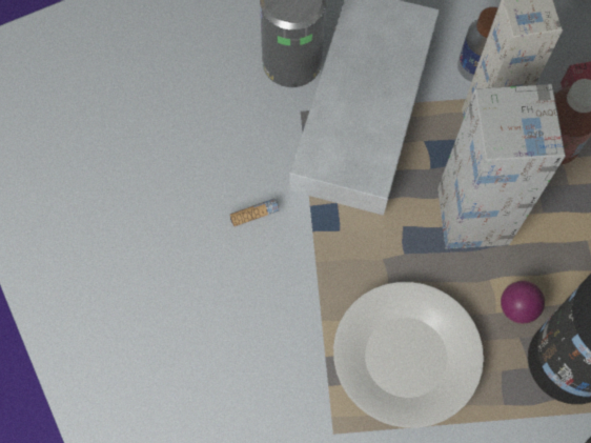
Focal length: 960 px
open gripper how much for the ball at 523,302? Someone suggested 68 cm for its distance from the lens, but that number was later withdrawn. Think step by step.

Distance from the camera ≈ 93.3 cm
Edges: (501, 301), (544, 301)
Size in pixels = 544 - 501 = 43 px
Actual size = distance from the camera · size in pixels / focal length = 93.3 · 43 / 960 = 4.2 cm
